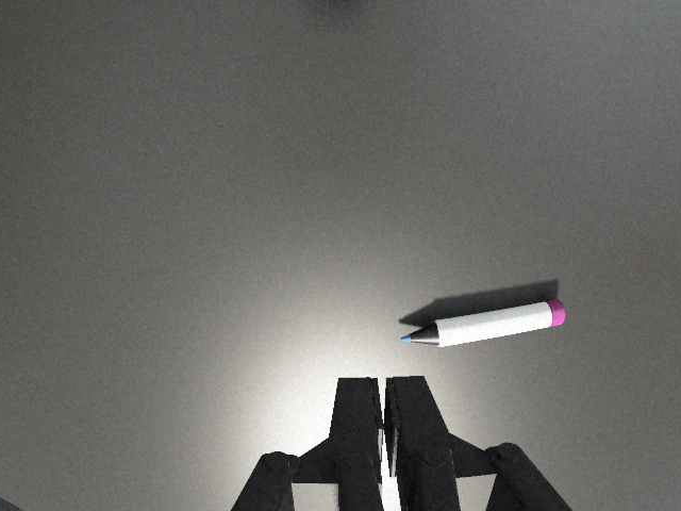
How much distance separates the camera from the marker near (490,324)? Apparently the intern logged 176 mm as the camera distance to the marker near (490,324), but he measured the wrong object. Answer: ~232 mm
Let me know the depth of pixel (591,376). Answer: ~265 mm
